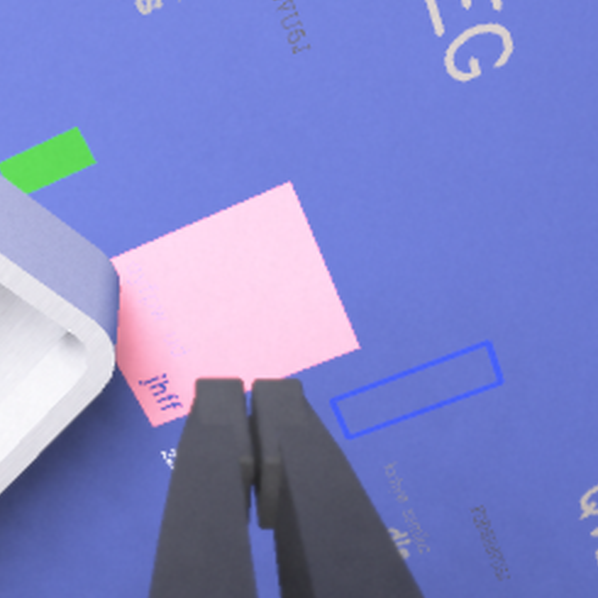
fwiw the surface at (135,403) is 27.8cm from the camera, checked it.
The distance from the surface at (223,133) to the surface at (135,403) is 9.8cm.
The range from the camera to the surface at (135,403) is 27.8cm.
